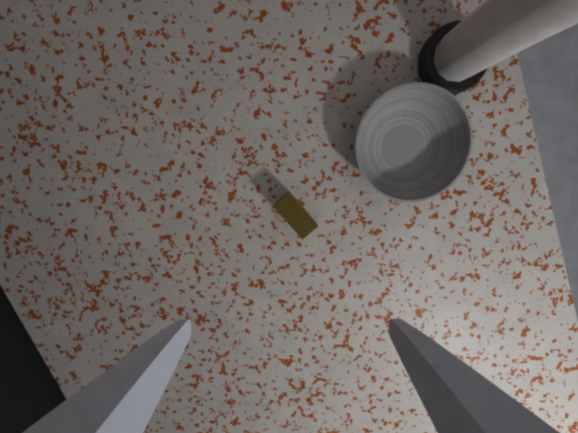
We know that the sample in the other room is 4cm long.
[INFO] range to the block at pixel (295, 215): 38cm
